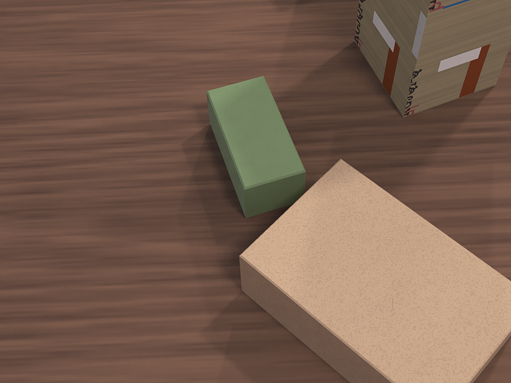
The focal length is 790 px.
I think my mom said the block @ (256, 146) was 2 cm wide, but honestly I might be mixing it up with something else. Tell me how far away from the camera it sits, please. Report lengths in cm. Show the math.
True size ≈ 4.2 cm
Edges: (223, 157), (288, 133)
Size in the image = √((288 − 223)² + (157 − 133)²) = 69 px
Distance from the camera = focal length × true size / size in the image = 790 × 4.2 / 69 = 48.1 cm
